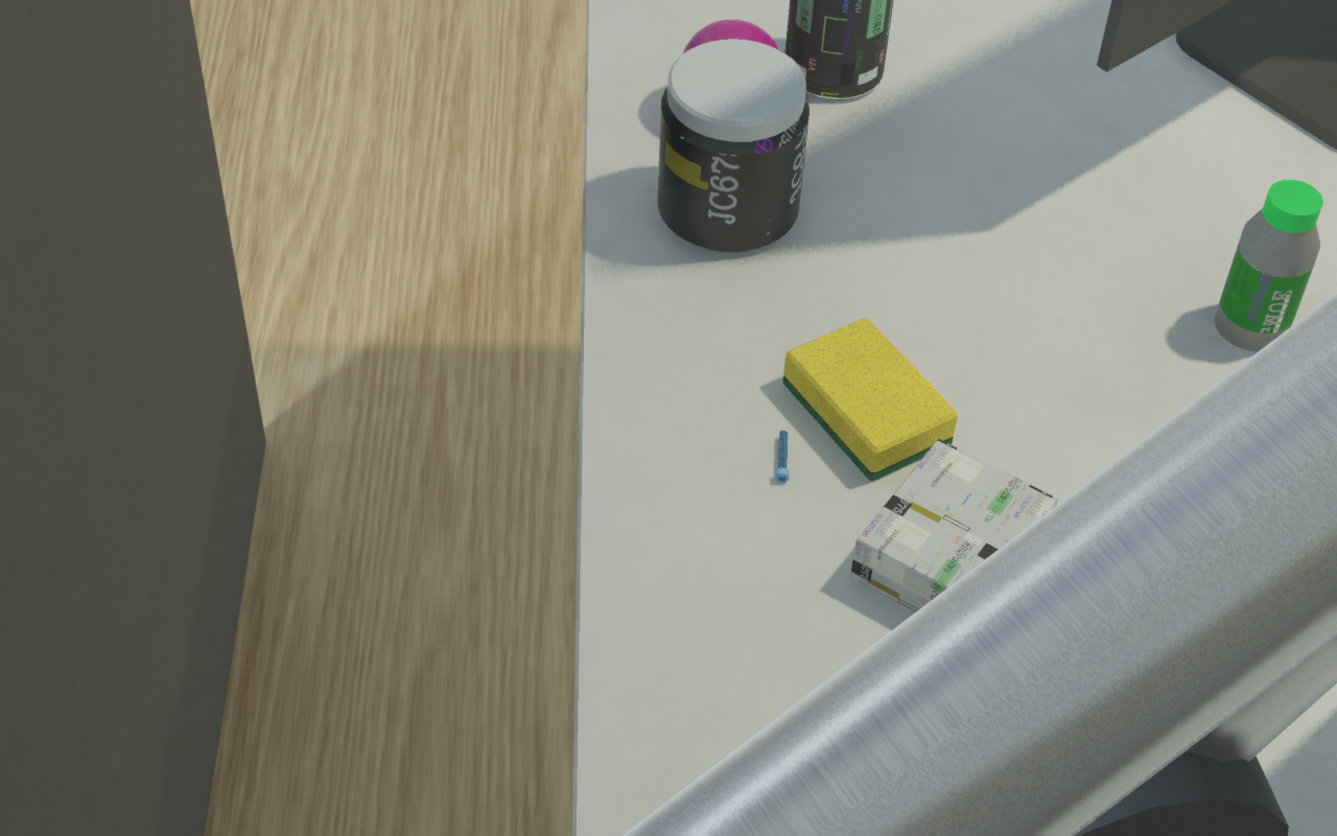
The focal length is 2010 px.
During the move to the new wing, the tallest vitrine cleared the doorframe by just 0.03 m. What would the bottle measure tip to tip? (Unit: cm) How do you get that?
Depth ≈ 114.0 cm
Opposite edges: (1245, 348), (1300, 181)
Size in pixels = √((1300 − 1245)² + (348 − 181)²) = 176 px
Physical size = depth × size in pixels ÷ focal length = 114.0 × 176 ÷ 2010 = 10.0 cm
